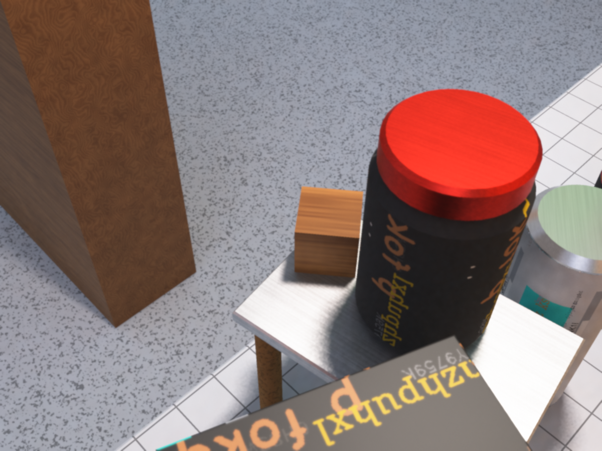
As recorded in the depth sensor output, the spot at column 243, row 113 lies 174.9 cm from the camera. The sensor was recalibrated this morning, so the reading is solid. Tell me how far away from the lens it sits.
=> 174.9 cm.
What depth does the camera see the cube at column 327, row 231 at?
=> 30.3 cm.
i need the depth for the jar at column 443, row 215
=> 22.9 cm.
